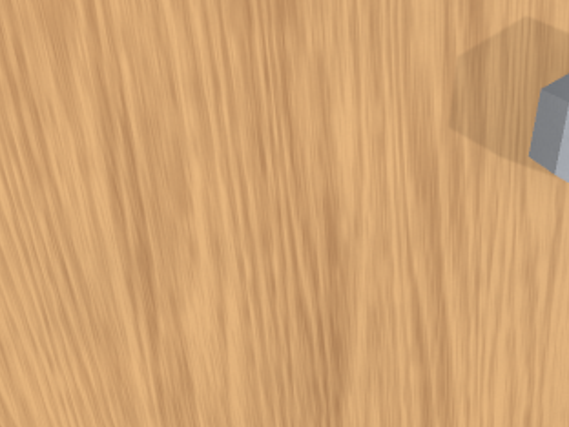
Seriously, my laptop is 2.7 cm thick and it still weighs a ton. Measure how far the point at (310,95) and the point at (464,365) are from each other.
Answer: Around 8.3 cm, point to point.
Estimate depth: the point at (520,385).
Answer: 20.4 cm, roughly.
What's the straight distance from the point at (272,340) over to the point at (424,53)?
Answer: That's roughly 7.5 cm.
